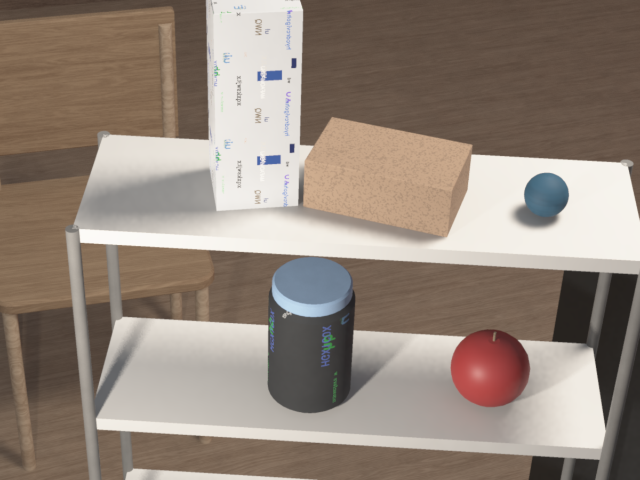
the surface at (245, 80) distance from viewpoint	117.8 centimetres.
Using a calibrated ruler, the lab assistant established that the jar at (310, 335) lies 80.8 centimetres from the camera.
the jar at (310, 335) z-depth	80.8 centimetres.
